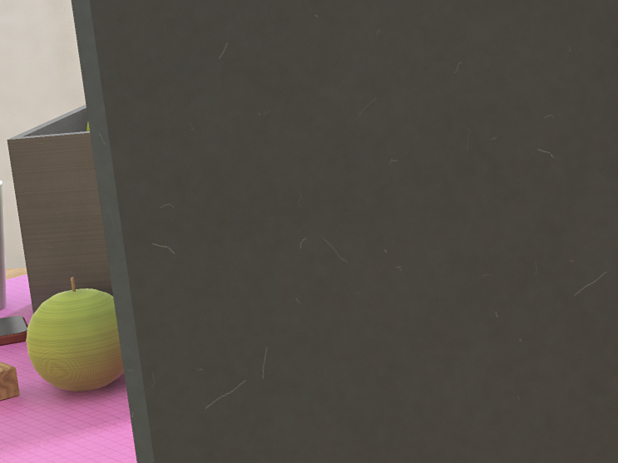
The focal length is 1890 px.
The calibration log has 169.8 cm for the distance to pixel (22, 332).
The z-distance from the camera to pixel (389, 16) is 117.5 cm.
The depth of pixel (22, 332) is 169.8 cm.
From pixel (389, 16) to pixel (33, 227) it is 56 cm.
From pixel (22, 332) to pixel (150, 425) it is 61.5 cm.
